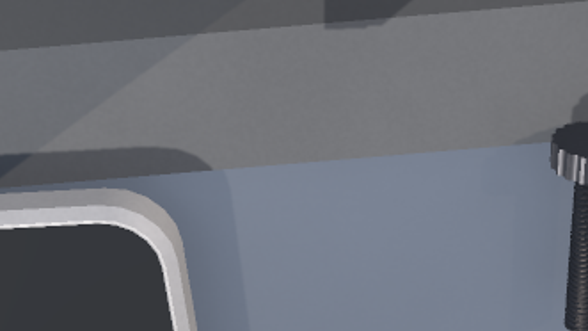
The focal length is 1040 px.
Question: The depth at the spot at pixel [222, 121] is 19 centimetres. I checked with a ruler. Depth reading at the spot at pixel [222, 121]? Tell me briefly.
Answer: From what you told me, 19 centimetres.

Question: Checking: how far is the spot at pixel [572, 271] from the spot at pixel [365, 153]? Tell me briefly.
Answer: It comes to 4 centimetres.

